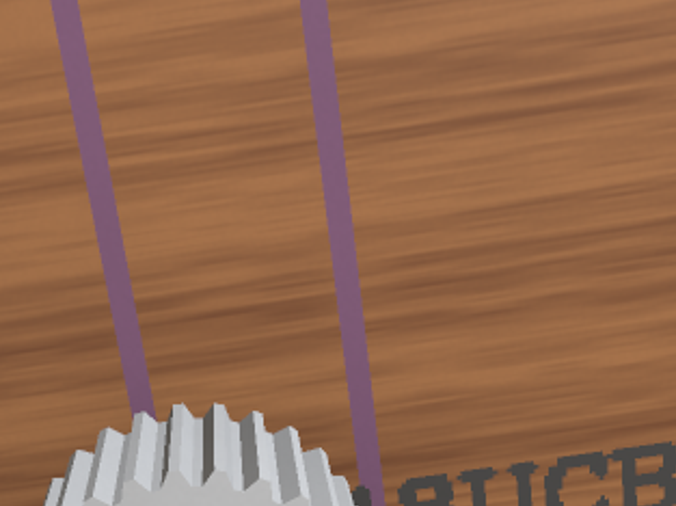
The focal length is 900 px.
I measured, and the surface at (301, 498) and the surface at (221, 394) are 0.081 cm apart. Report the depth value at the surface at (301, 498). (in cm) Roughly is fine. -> It's roughly 10 cm from the lens.
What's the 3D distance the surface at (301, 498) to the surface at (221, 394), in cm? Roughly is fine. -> That 0.081 cm doesn't fit this picture. I'd estimate 2 cm.
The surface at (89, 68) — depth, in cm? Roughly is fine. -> About 10 cm.
